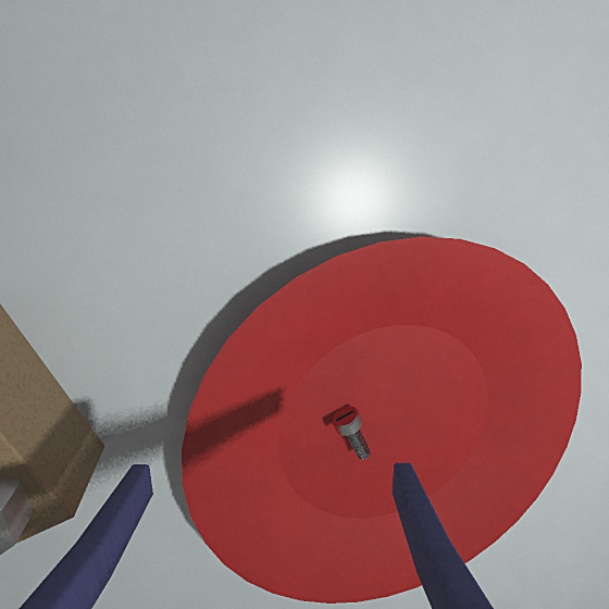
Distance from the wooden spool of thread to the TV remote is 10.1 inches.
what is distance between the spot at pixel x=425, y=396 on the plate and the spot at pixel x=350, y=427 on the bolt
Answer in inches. The distance is about 2.1 inches.
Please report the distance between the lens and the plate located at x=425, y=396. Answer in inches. The depth is 8.2 inches.
